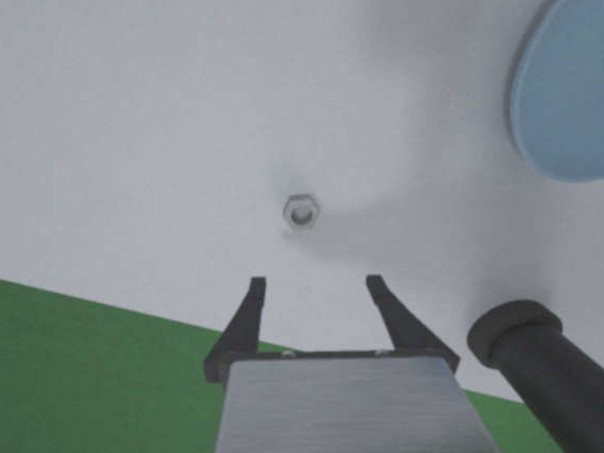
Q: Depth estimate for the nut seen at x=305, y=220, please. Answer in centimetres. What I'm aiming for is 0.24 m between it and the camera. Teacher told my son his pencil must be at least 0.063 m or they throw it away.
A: 21.8
